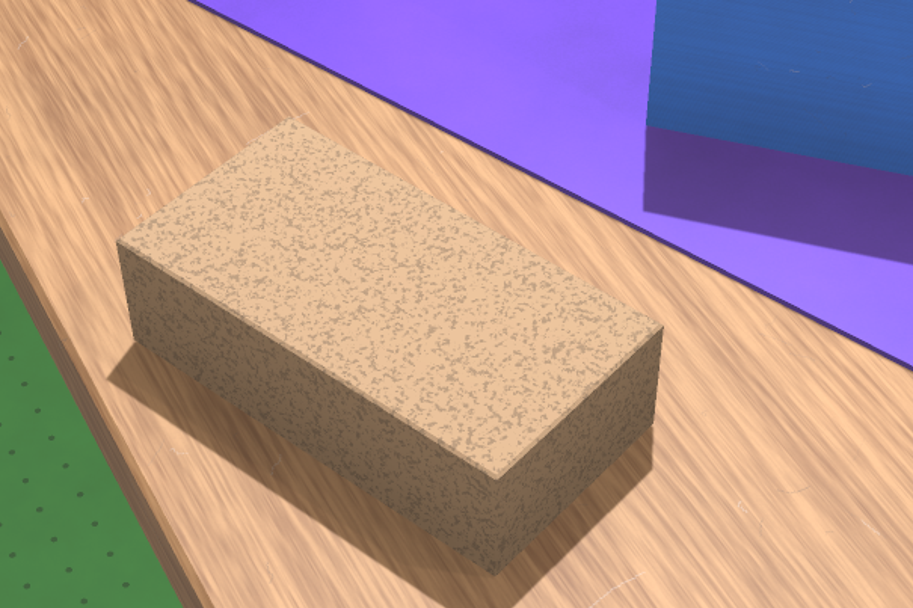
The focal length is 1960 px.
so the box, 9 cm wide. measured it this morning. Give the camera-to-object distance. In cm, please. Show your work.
True size = 9.0 cm (as stated)
Edges: (305, 452), (462, 212)
Size in pixels = √((462 − 305)² + (452 − 212)²) = 287 px
Depth = focal length × true size ÷ size in pixels = 1960 × 9.0 ÷ 287 = 61.5 cm
